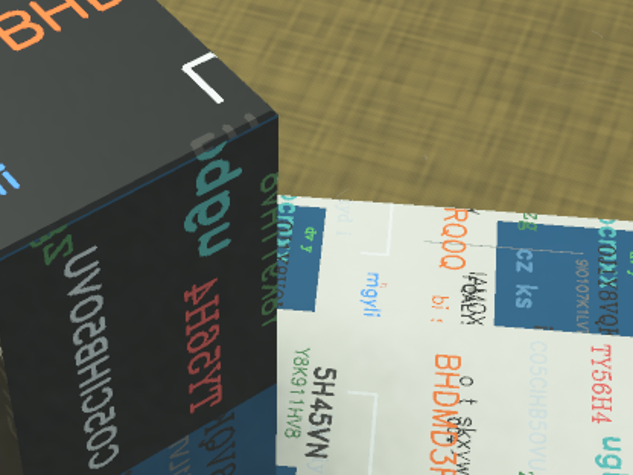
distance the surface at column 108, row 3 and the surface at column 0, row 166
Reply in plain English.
My estimate is 42 mm.
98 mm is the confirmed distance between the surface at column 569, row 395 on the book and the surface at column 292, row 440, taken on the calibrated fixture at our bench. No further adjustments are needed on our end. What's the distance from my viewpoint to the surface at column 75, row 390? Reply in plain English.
It's 316 mm away.
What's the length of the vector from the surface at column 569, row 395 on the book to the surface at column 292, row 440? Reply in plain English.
You said it's 98 mm.
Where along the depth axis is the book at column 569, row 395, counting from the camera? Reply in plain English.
The camera is 641 mm from the book at column 569, row 395.
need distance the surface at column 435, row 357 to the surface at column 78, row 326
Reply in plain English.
It comes to 356 mm.
